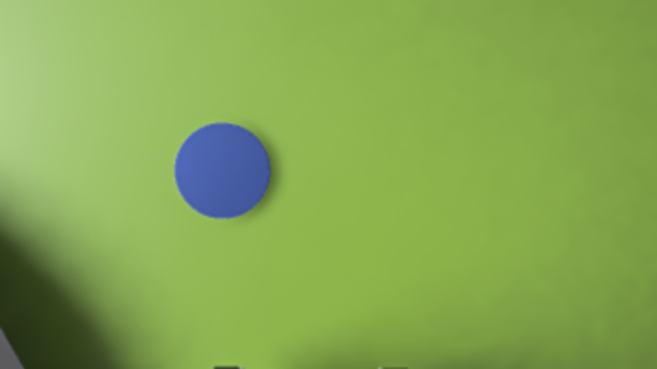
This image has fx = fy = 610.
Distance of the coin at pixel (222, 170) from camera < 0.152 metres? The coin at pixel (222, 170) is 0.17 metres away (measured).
no

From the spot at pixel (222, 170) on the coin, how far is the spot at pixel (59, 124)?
0.052 metres

